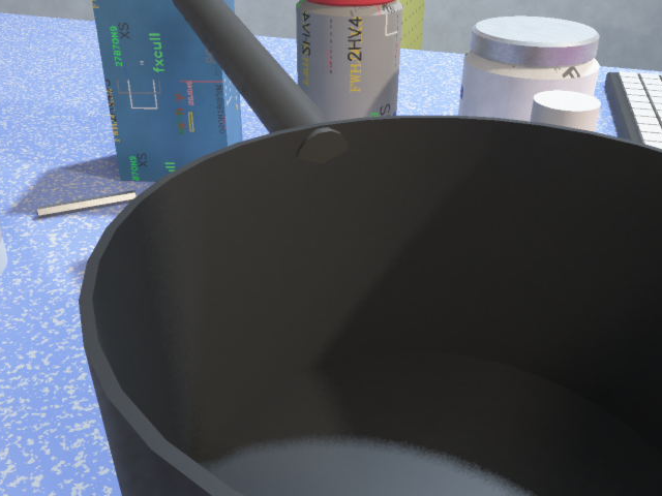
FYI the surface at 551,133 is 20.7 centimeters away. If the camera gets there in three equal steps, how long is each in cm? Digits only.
6.9
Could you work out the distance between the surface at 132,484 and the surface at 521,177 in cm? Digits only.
15.2
